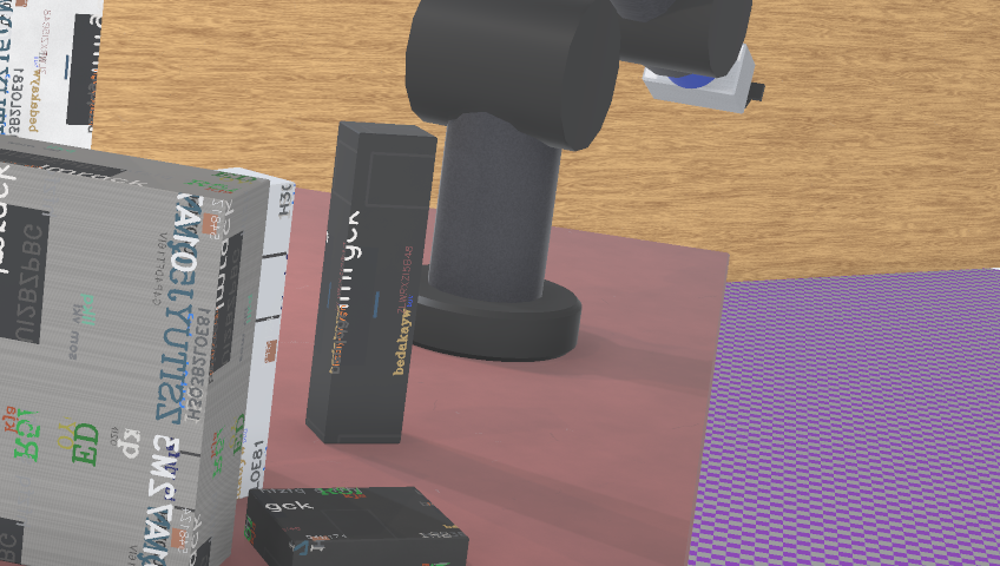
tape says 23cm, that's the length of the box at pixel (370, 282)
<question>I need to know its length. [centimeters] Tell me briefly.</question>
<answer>23cm end to end.</answer>
